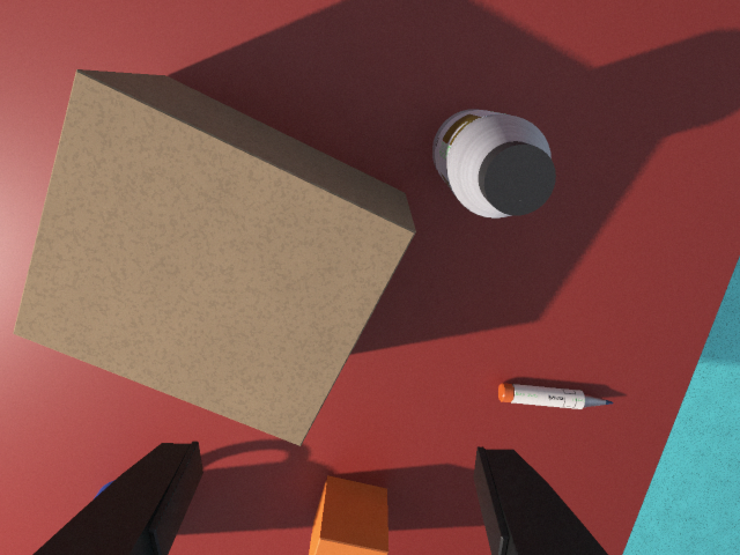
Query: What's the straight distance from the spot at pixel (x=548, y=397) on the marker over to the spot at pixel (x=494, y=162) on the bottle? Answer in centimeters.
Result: 22.6cm.
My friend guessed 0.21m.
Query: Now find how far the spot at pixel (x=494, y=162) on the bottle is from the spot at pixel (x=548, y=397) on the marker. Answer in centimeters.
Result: 22.6cm.
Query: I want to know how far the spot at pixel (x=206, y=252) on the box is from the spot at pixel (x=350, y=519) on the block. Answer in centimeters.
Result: 24.9cm.
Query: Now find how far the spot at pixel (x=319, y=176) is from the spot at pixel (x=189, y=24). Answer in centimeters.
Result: 13.5cm.
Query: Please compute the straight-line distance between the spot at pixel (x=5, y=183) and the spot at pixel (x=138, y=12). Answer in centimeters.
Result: 14.6cm.
